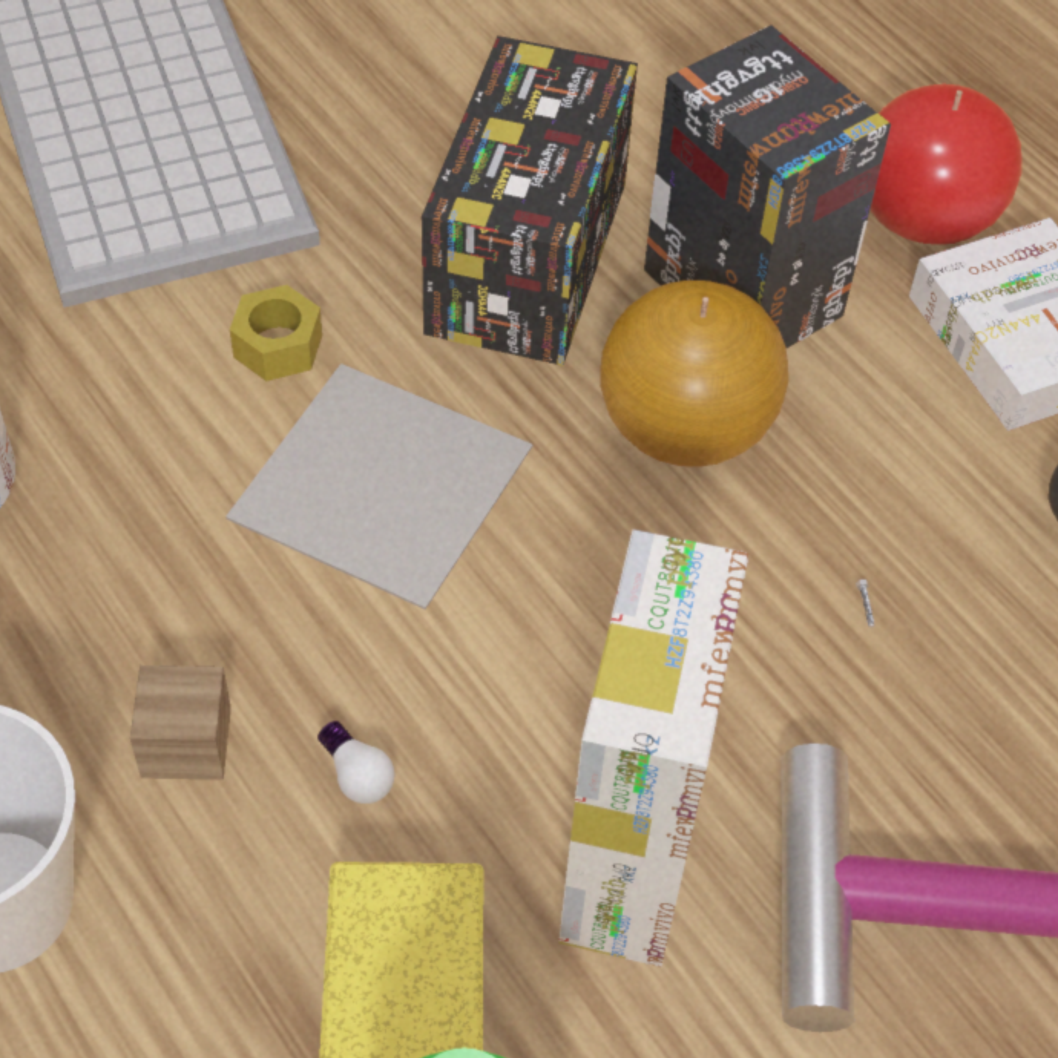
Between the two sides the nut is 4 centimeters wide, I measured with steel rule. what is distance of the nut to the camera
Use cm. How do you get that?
Physical span ≈ 4.0 cm (as stated)
Opposite edges: (231, 343), (321, 322)
Span in the image = √((321 - 231)² + (343 - 322)²) = 92 px
Focal length ≈ 1920 px
Depth = focal length × physical span / span in the image = 1920 × 4.0 / 92 = 83.5 cm
